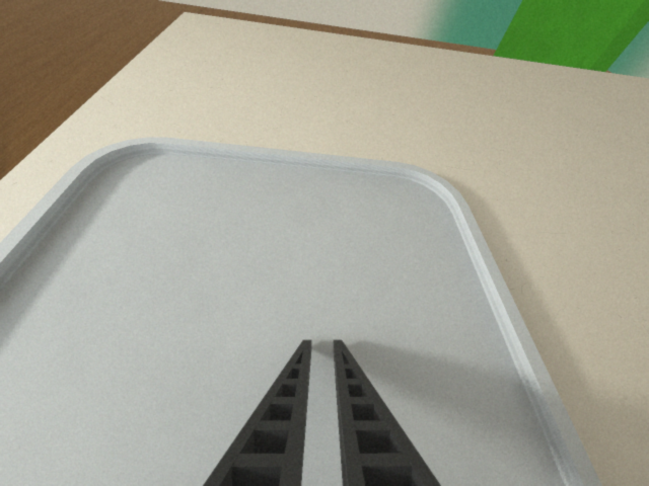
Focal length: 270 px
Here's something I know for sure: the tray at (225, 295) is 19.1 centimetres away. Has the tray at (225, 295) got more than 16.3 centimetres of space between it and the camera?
Yes
